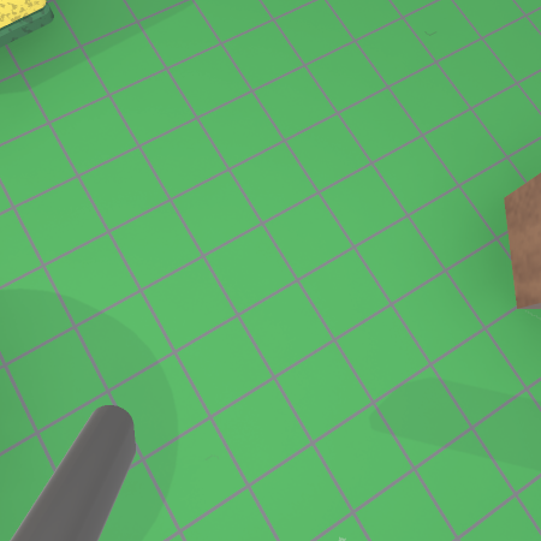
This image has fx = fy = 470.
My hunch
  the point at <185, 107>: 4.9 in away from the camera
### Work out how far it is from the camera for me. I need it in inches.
about 6.4 in

